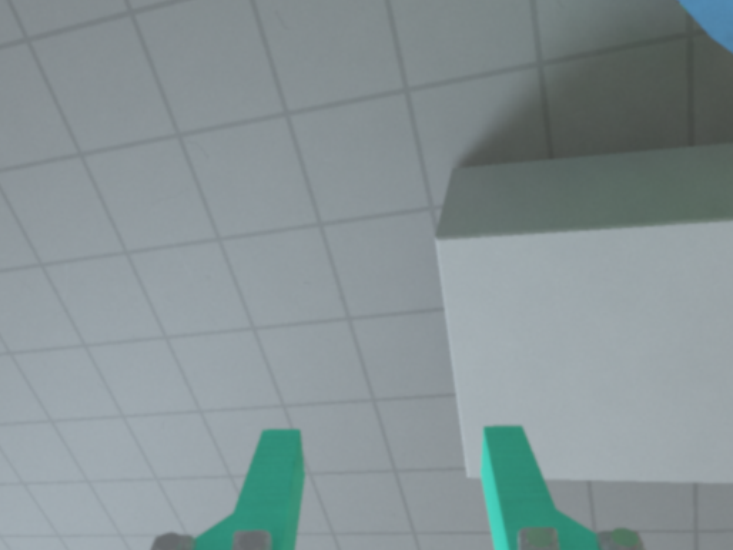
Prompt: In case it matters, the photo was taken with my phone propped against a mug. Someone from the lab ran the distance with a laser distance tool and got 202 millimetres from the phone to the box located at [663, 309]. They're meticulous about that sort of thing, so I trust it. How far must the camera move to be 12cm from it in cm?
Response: 8.2

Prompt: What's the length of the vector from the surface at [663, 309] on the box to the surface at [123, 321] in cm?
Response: 22.5

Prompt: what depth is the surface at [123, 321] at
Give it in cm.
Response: 31.7

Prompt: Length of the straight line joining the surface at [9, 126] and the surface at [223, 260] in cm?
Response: 9.6

